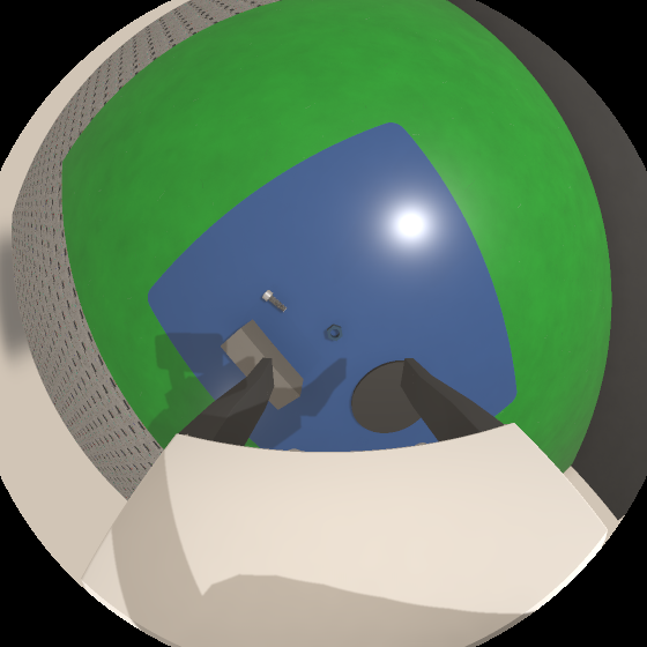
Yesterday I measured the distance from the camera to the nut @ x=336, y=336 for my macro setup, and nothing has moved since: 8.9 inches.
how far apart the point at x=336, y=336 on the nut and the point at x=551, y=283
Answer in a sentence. It comes to 13.7 inches.
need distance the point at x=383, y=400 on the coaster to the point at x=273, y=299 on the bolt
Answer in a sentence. I get 6.6 inches.
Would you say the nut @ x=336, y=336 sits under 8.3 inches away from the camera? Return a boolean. False
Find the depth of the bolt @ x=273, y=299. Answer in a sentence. It's 8.5 inches away.
